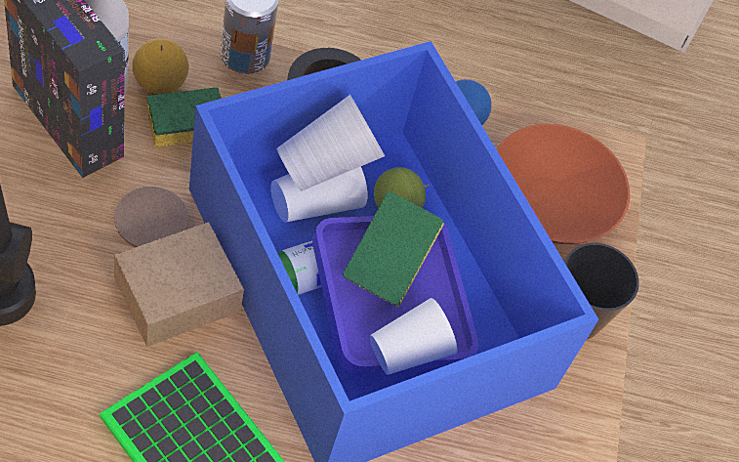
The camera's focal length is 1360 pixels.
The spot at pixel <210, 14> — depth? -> I'd say 8.7ft.
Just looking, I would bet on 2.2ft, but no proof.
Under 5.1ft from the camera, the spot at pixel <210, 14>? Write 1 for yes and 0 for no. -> 0
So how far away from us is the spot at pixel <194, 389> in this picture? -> Estimated at 4.9ft.
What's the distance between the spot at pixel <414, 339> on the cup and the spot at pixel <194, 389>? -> Close to 0.8ft.
